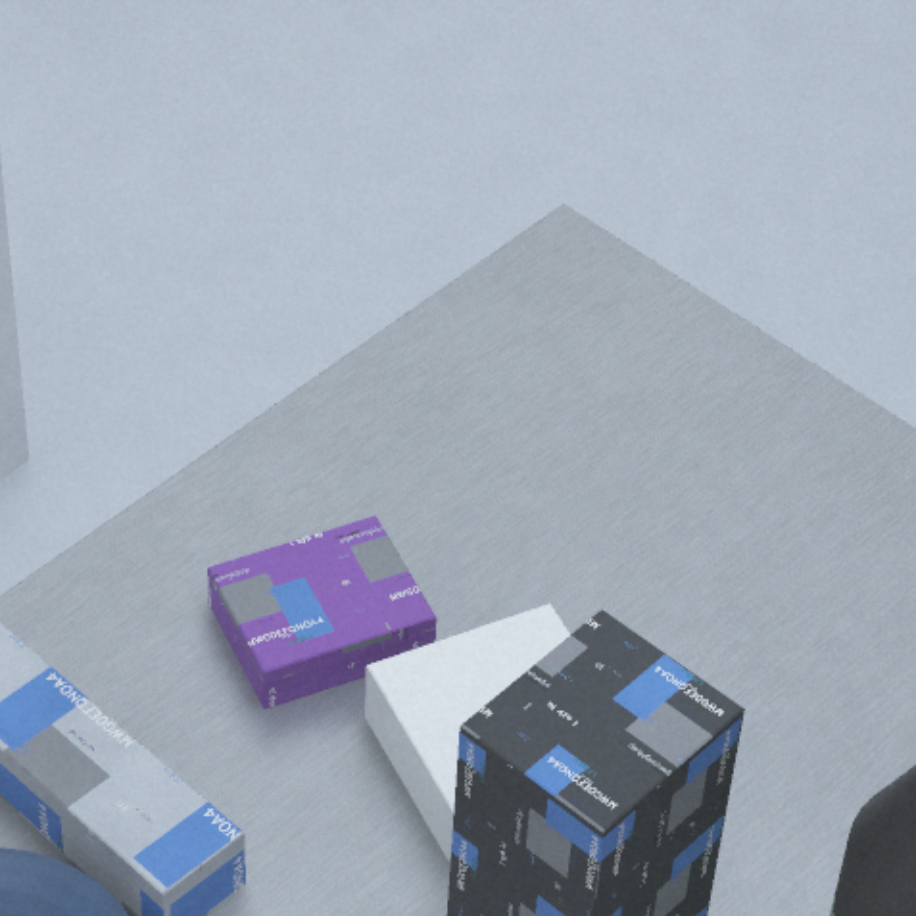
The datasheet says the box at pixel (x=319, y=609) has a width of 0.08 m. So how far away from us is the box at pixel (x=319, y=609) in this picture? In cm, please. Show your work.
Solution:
Actual size = 8.0 cm, as given
Endpoints: (230, 640), (412, 580)
Size in the image = sqrt((412 - 230)**2 + (640 - 580)**2) = 192 px
Focal length ~ 3000 px
Depth = focal length * actual size / size in the image = 3000 * 8.0 / 192 = 125.0 cm
